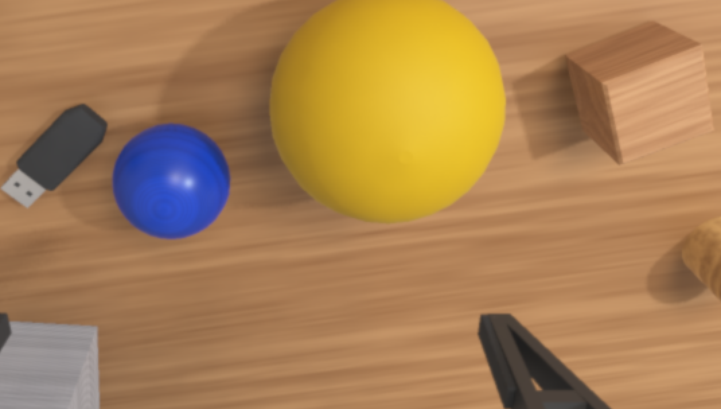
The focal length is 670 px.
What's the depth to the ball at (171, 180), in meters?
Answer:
0.207 meters.
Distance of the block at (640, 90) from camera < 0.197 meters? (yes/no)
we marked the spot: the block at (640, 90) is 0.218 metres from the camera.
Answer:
No.
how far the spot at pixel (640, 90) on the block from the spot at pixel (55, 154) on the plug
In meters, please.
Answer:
0.198 meters.
